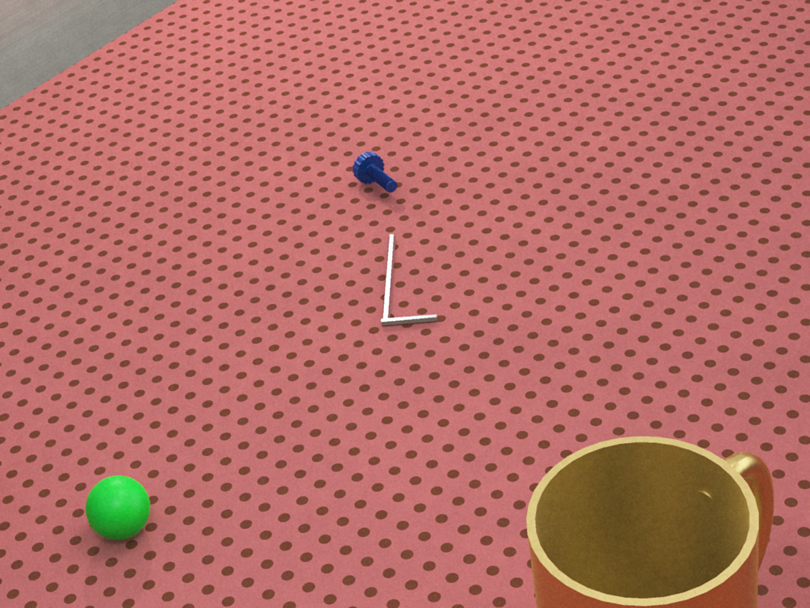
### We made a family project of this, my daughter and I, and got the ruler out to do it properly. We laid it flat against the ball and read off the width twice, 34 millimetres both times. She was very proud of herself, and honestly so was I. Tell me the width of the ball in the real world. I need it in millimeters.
34 millimetres

